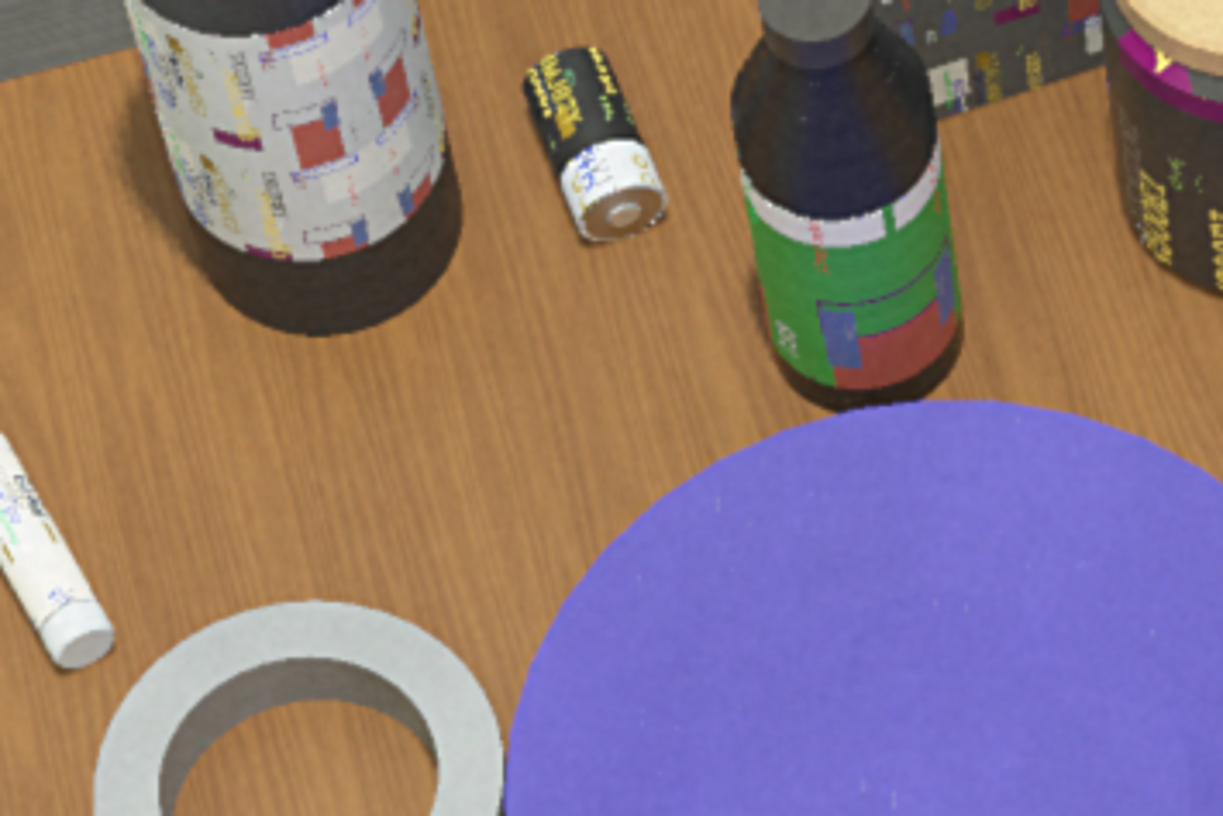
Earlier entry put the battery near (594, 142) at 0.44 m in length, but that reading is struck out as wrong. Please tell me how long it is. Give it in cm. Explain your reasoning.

Depth ≈ 231.3 cm
Endpoints: (555, 53), (631, 234)
Size in the image = √((631 - 555)² + (234 - 53)²) = 196 px
Focal length ≈ 8270 px
True size = depth · size in the image / focal length = 231.3 · 196 / 8270 = 5.5 cm
